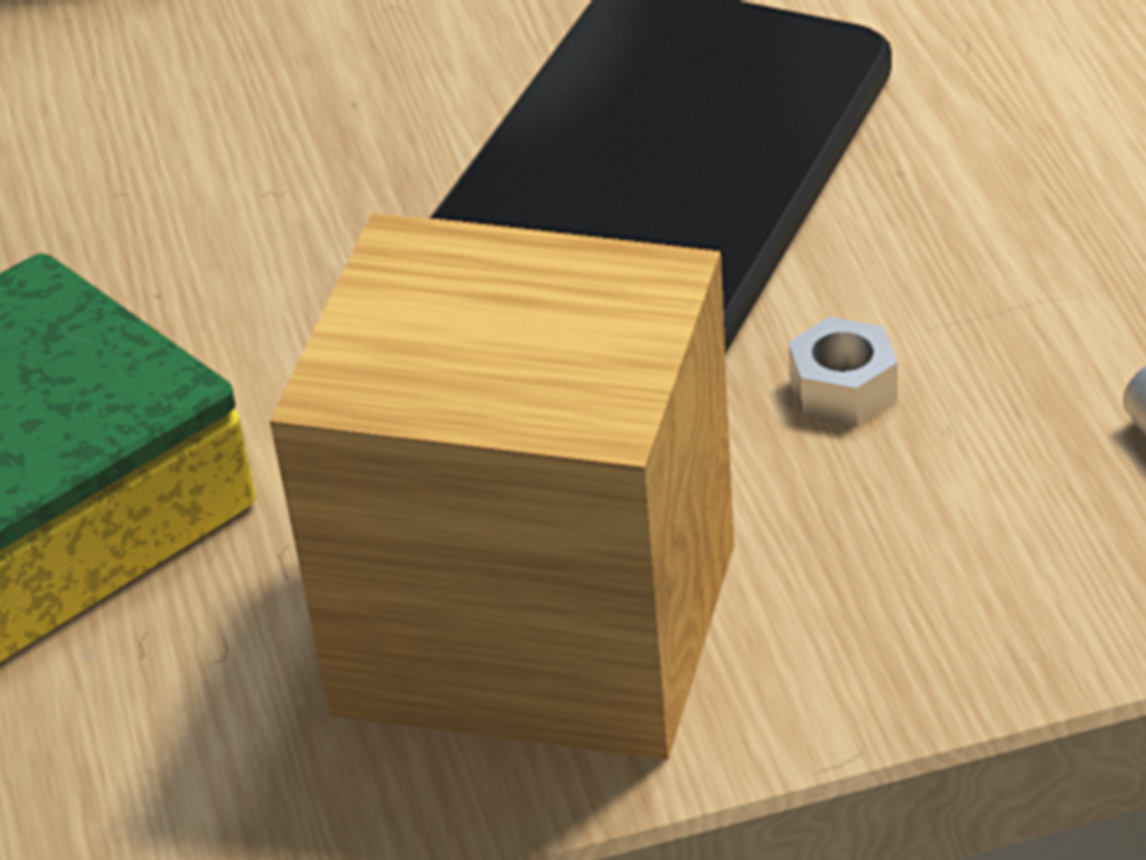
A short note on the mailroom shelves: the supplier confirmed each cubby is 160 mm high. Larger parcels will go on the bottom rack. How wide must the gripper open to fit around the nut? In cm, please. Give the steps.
Distance: about 54.8 cm
Endpoints: (790, 371), (896, 371)
Span in pixels = 896 - 790 = 106 px
Focal length: about 2830 px
Real span = distance * span in pixels / focal length = 54.8 * 106 / 2830 = 2.1 cm
